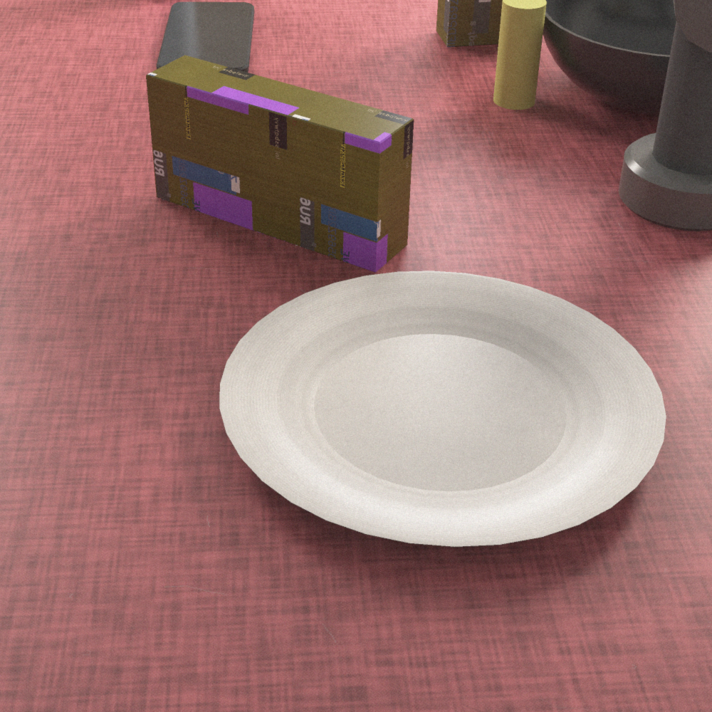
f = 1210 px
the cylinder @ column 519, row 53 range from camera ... 95 centimetres
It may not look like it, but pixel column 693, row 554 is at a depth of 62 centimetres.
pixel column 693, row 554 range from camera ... 62 centimetres
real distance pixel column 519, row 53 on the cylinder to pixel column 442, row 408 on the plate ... 43.7 centimetres
